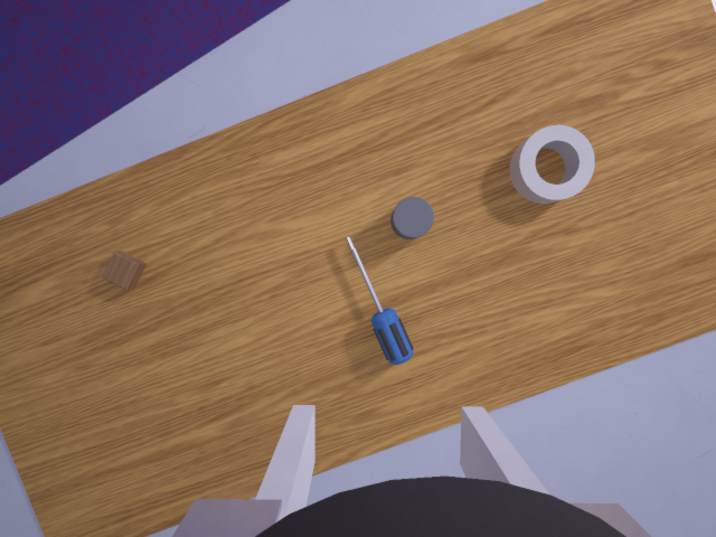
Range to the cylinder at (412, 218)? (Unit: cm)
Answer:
26 centimetres
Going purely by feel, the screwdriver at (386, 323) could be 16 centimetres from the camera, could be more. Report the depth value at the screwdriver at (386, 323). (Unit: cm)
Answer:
27 centimetres
